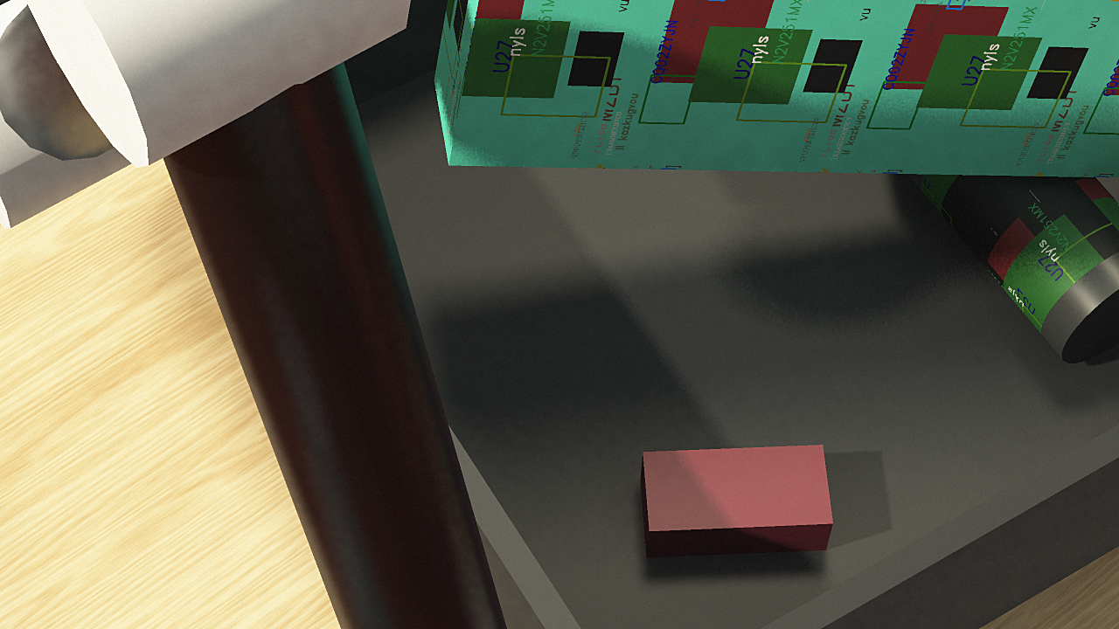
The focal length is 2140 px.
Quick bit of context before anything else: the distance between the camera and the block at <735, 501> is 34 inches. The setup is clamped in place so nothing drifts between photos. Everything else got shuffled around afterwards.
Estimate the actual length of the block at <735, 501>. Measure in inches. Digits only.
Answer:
3
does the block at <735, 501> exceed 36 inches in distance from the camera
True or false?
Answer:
false
